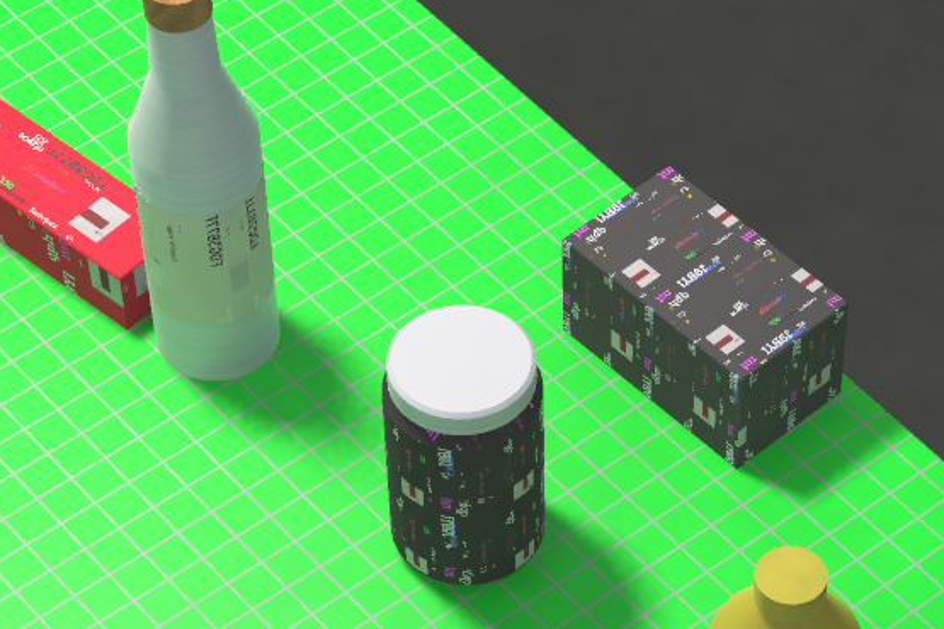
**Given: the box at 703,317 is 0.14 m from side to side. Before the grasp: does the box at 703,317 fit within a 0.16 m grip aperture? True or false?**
True

